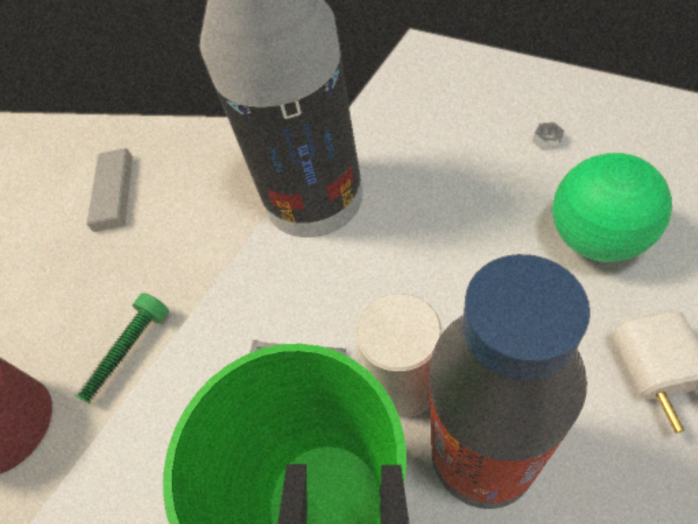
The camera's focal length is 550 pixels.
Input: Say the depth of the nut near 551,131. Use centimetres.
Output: around 35.7 cm
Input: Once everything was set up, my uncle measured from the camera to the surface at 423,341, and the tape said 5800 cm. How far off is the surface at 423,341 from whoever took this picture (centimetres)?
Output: Roughly 22.6 cm. The 5800 cm figure must have the wrong number or unit.
